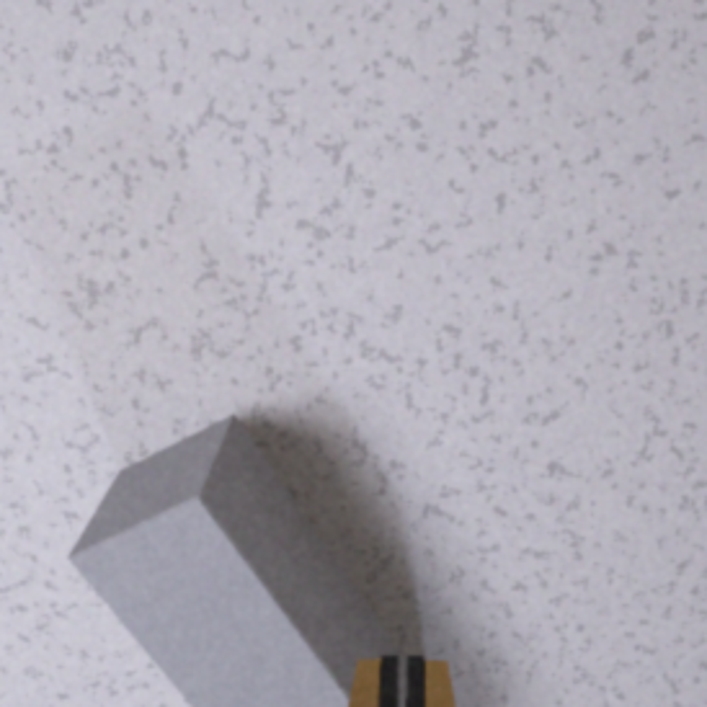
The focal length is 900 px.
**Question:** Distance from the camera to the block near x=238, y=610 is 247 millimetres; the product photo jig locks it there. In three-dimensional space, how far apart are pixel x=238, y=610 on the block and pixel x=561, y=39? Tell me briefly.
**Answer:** Straight line: 172 millimetres.

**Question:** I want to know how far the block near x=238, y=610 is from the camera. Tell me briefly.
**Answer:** According to the information above, 247 millimetres.

